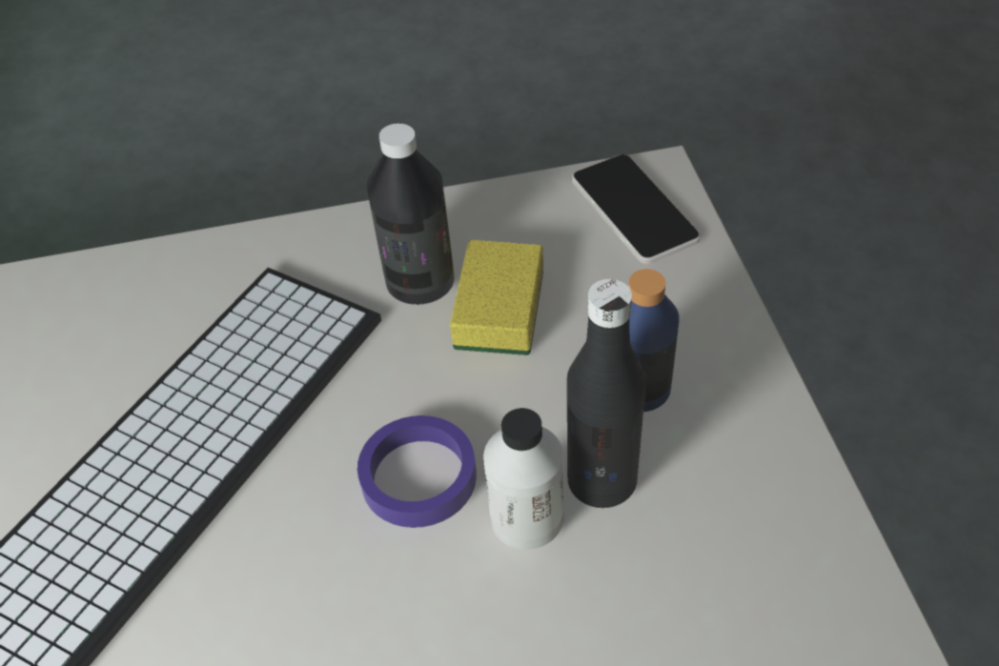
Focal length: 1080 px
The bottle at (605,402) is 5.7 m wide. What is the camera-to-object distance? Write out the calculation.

5.7 m can't be right, so I'll go by the picture.
True size: about 5.7 cm
Edge pixels: (567, 393), (644, 393)
Size in the image = 644 - 567 = 77 px
Distance = focal length * true size / size in the image = 1080 * 5.7 / 77 = 79.9 cm
